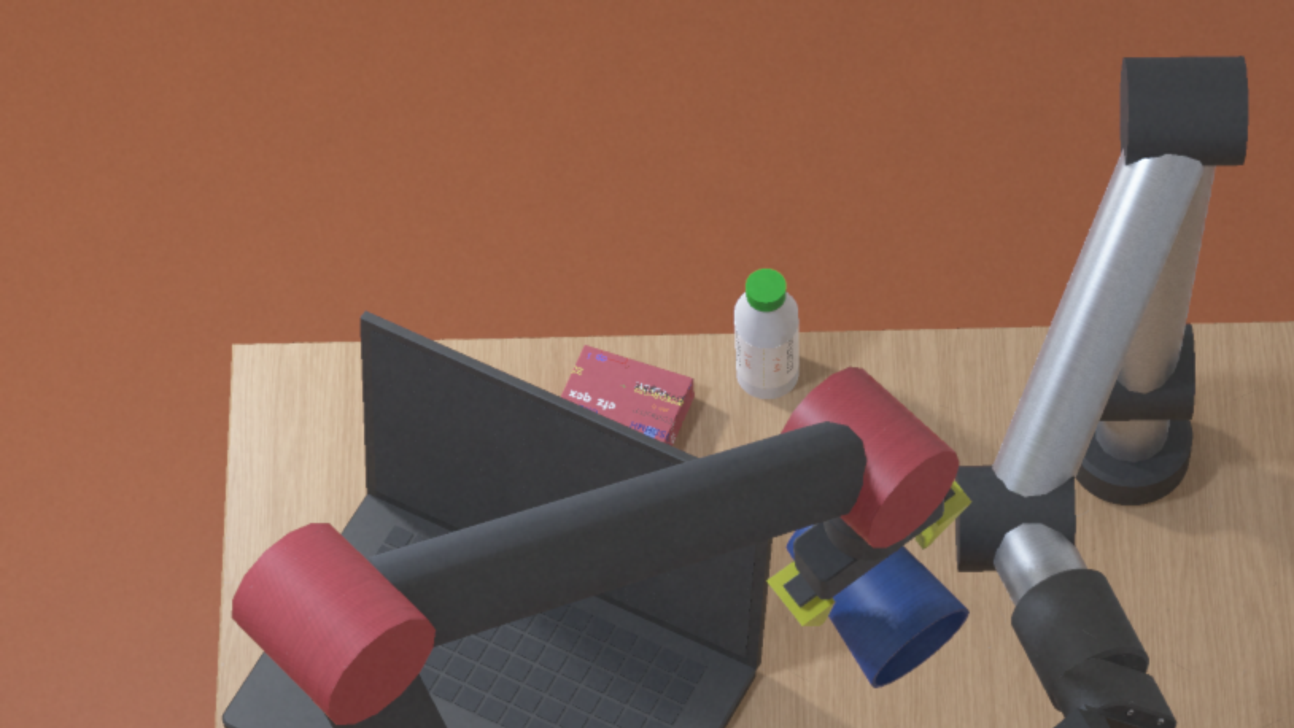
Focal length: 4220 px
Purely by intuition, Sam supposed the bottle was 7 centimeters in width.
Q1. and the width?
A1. 5 centimeters

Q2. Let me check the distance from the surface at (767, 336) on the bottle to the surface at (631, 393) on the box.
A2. 12 centimeters

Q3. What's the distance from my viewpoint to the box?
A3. 318 centimeters

